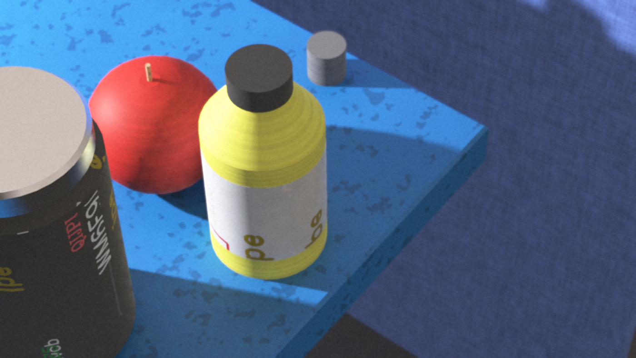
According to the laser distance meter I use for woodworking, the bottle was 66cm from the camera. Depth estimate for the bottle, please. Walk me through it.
Distance = 66.0 cm (given)
So the depth is 66.0 cm.
